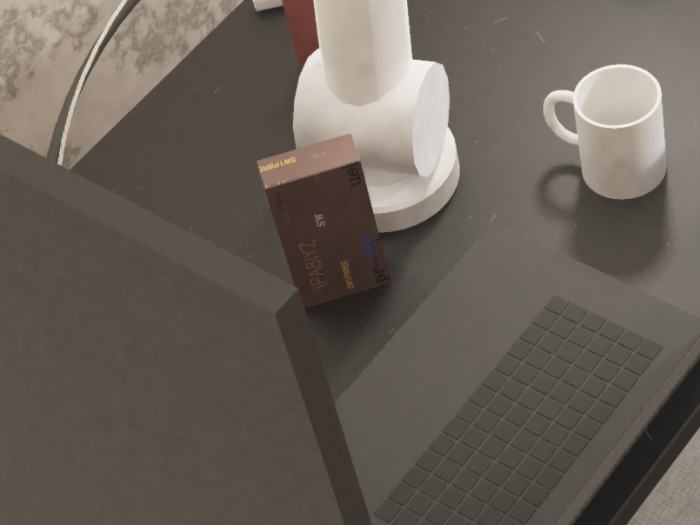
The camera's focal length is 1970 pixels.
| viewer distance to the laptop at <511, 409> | 165 cm |
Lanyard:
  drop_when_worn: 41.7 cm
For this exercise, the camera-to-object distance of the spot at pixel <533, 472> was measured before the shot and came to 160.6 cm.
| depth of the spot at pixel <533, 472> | 160.6 cm |
